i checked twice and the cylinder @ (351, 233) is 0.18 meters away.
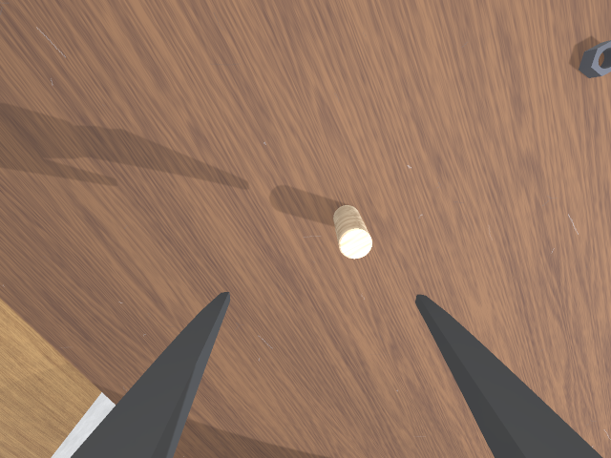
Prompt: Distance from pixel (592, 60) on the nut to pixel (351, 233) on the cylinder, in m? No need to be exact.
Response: 0.2 meters

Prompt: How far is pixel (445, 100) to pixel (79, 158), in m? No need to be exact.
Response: 0.29 meters

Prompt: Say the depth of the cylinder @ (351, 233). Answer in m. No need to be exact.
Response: 0.18 meters

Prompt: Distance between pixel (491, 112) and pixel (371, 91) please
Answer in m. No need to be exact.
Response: 0.09 meters

